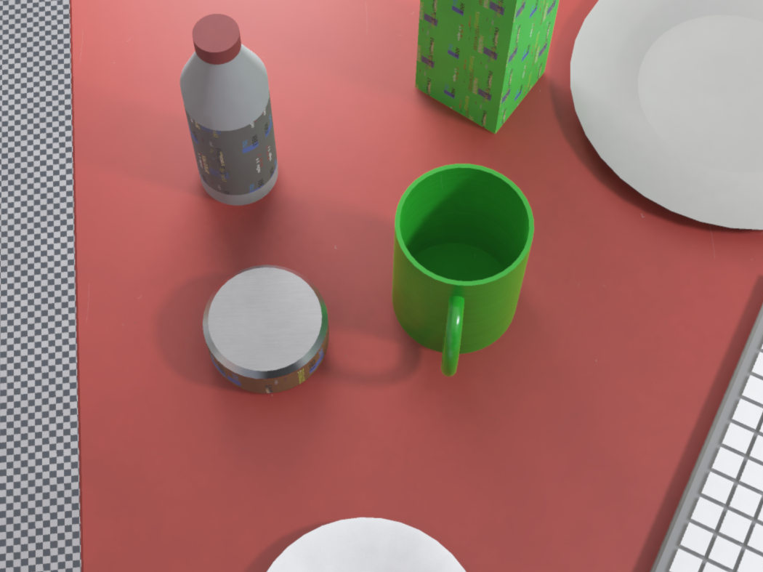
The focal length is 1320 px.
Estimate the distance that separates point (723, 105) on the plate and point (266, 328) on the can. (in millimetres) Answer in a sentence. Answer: They're about 393 millimeters apart.
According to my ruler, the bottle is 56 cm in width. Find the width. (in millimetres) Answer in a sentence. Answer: I think there's been a mix-up: it looks like 56 millimeters, not 56 cm.
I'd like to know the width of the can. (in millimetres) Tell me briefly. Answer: 84 millimeters
